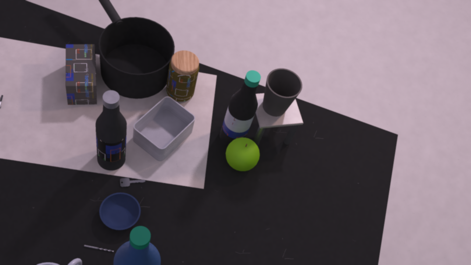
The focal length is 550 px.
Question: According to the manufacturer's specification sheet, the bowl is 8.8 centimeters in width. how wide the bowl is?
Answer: 8.8 centimeters

